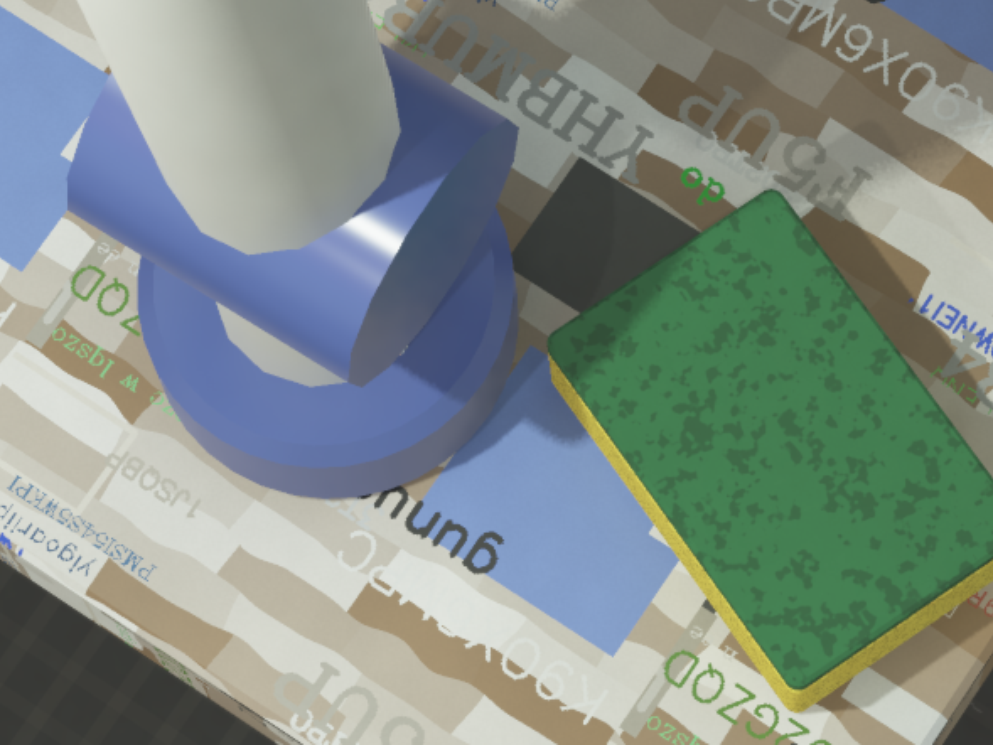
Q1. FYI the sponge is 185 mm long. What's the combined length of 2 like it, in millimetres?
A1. 370 millimetres.

